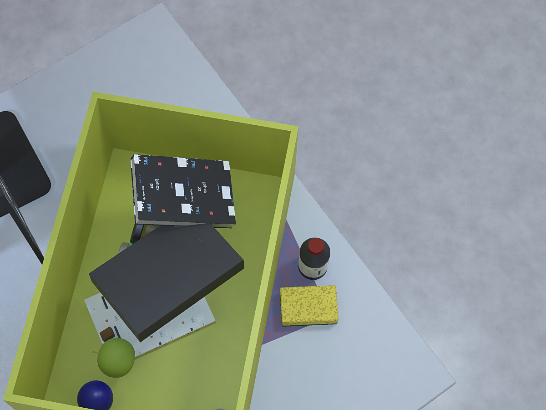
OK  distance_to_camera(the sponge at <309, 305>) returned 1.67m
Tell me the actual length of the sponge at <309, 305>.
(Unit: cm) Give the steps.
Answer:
Depth = 167.0 cm (given)
Edges: (281, 307), (337, 304)
Size in the image = sqrt((337 - 281)^2 + (307 - 304)^2) = 56 px
Focal length ≈ 970 px
Real size = depth * size in the image / focal length = 167.0 * 56 / 970 = 9.6 cm
